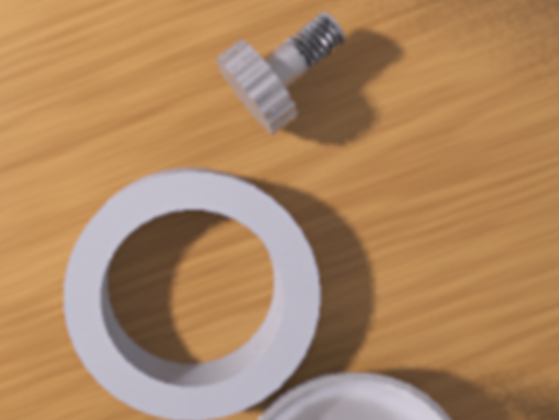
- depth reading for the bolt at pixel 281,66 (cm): 23.2
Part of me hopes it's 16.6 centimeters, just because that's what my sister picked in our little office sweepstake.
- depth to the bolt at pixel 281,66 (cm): 23.2
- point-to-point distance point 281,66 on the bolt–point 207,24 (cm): 4.3
